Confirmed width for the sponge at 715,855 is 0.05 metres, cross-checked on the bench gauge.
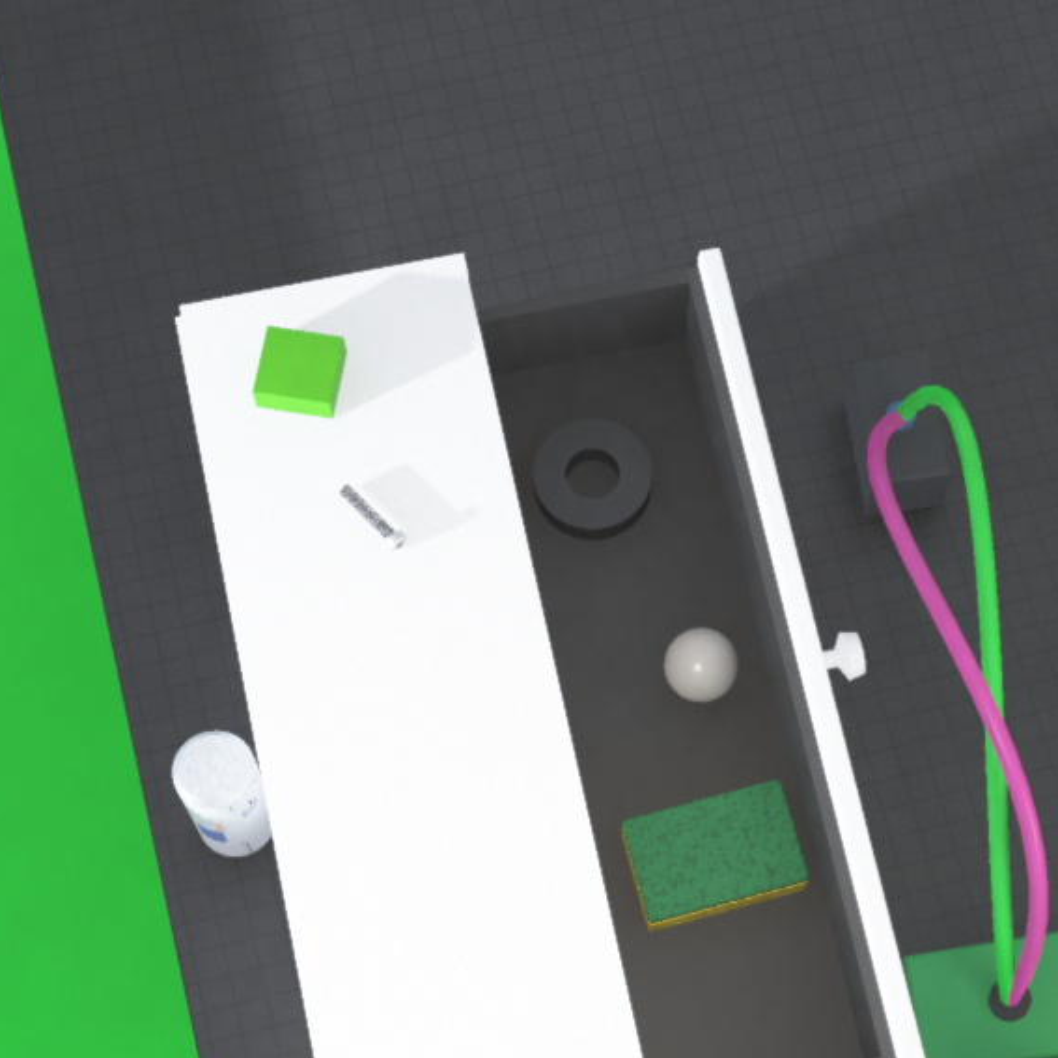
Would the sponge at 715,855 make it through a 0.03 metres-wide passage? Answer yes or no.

no

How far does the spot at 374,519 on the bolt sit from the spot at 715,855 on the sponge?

0.21 metres

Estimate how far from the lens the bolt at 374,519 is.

1.24 metres

